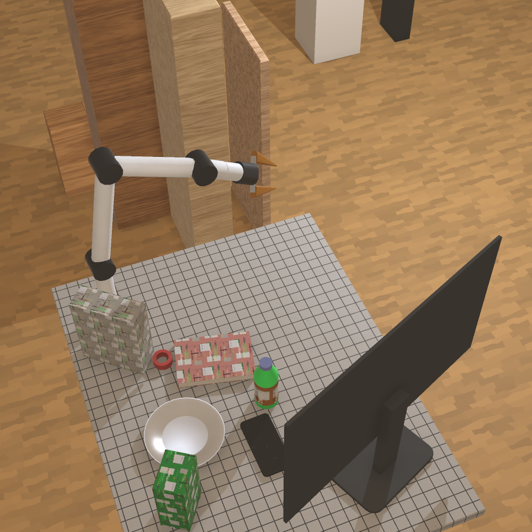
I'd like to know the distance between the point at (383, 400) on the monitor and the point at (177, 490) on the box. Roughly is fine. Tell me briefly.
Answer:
Straight line: 0.5 m.
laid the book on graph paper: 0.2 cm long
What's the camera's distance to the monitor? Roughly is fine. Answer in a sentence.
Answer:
I'd say 1.7 m.
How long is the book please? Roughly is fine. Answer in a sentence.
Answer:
It looks closer to 0.2 m, so I'd double-check that 0.2 cm.
